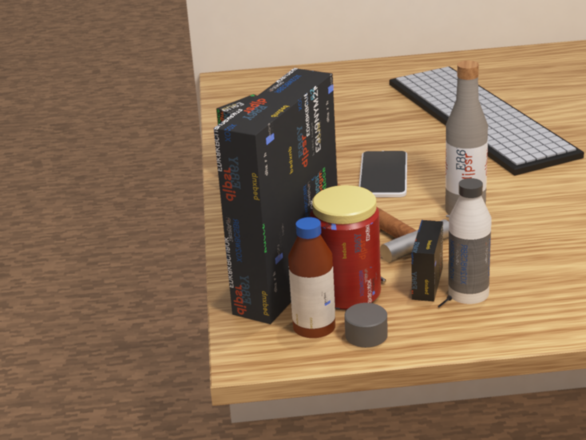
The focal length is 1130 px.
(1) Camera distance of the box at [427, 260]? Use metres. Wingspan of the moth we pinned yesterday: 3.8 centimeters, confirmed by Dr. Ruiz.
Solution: 1.45
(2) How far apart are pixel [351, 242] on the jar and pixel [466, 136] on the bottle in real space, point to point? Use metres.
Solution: 0.29
